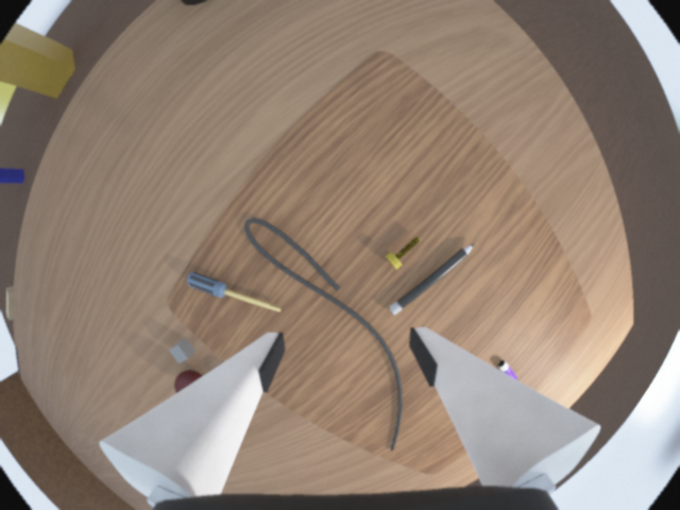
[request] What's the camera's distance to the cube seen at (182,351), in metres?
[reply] 0.209 m
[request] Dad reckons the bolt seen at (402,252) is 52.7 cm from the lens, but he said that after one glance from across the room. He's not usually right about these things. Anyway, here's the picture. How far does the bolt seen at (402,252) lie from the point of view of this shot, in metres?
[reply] 0.2 m
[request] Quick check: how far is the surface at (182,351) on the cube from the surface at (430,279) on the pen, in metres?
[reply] 0.256 m
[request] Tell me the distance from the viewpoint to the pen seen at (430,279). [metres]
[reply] 0.205 m
